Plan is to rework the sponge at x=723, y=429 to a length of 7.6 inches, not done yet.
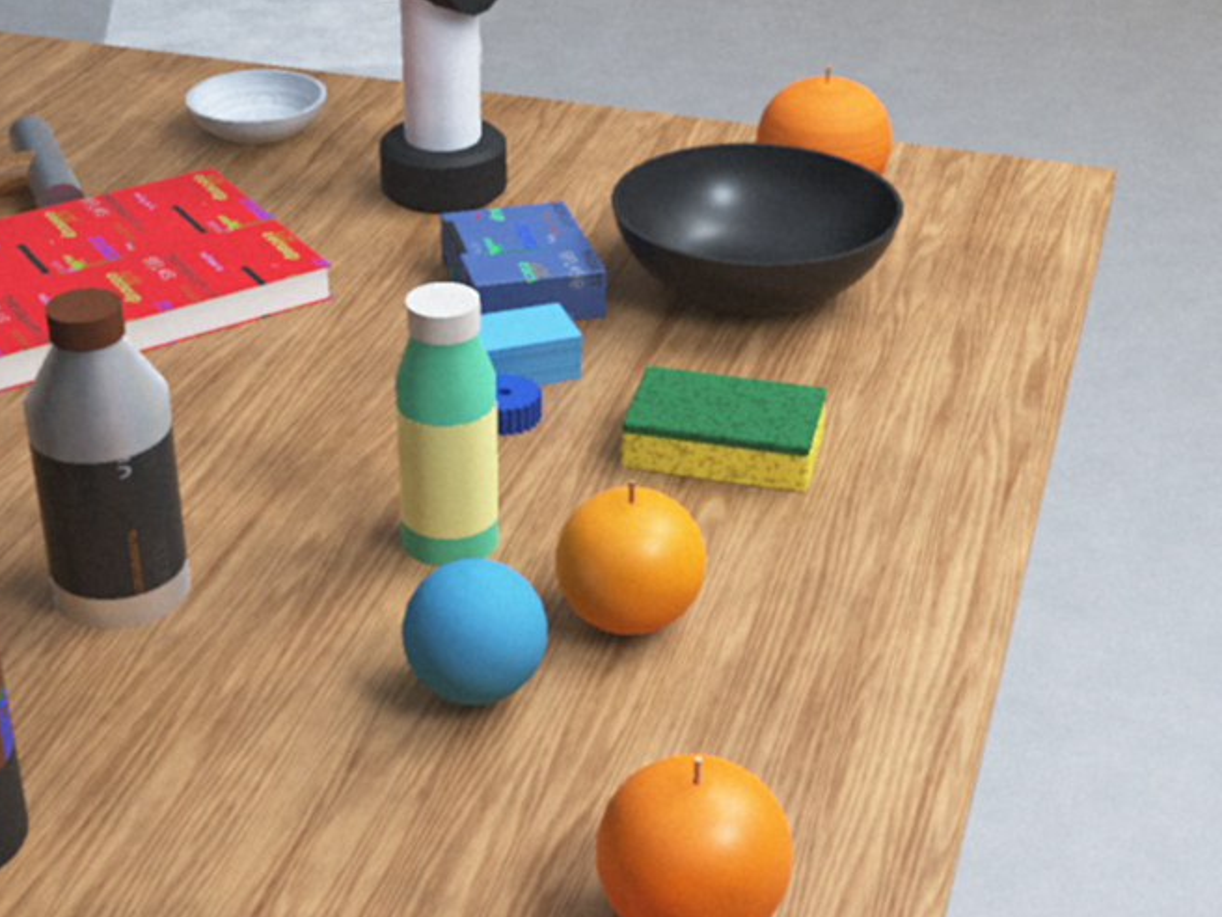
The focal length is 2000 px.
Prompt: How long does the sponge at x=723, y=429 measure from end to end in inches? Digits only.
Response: 3.5

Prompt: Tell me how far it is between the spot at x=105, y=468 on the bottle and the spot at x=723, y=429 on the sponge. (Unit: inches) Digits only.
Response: 11.2

